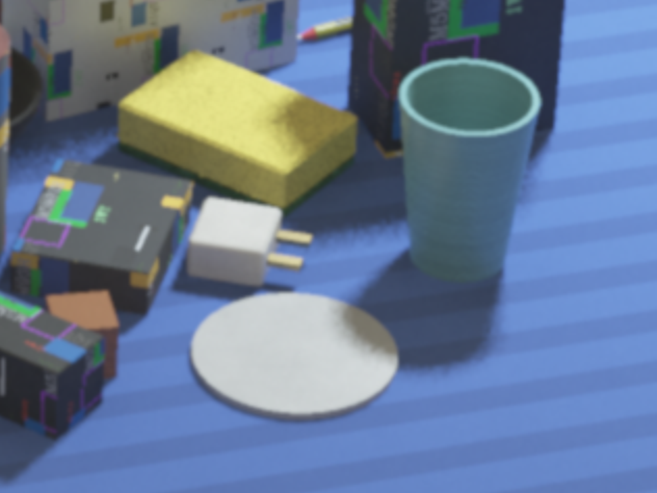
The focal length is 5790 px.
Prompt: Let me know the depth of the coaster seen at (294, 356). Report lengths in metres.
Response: 2.93 m.

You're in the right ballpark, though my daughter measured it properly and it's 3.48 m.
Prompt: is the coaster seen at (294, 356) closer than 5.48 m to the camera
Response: Yes.

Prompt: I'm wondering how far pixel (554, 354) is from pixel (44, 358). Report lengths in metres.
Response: 0.32 m.

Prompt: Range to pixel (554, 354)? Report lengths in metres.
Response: 3.5 m.

